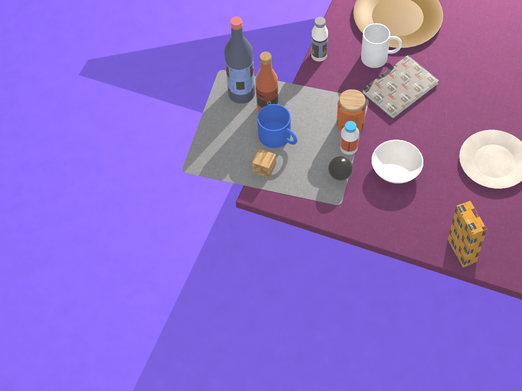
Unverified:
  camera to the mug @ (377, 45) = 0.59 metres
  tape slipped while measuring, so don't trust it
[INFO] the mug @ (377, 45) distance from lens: 2.87 metres
